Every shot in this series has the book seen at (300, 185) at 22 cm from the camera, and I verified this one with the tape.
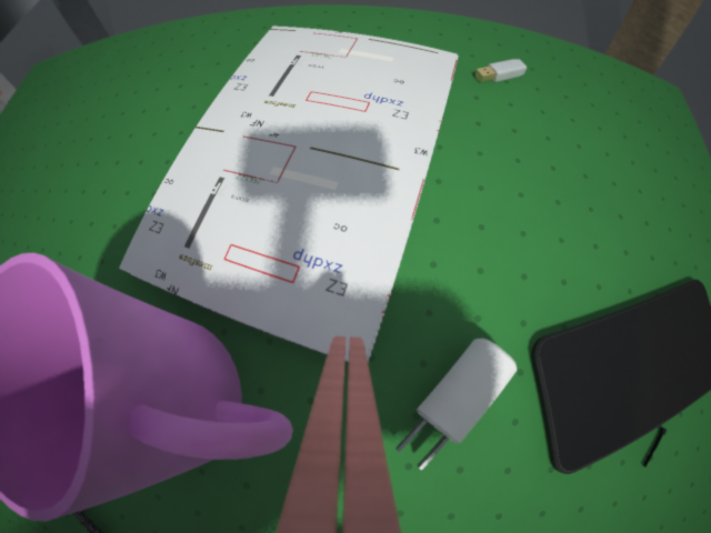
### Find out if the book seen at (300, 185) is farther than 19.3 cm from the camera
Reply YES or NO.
YES.

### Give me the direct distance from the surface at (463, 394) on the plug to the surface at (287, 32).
33.1 cm.

